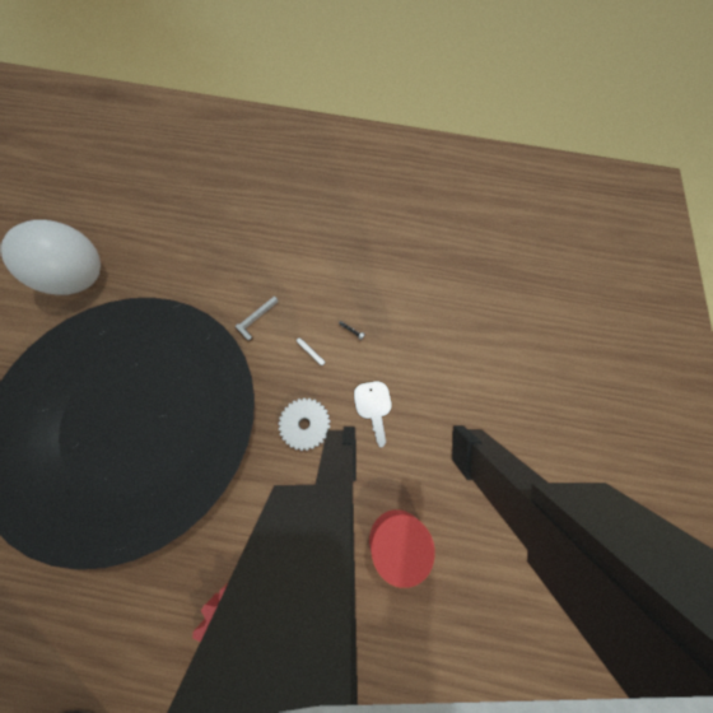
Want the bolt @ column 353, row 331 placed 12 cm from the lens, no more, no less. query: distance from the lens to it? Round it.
Its depth is about 26 cm.
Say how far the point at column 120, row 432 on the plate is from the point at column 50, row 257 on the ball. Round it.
My estimate is 14 cm.
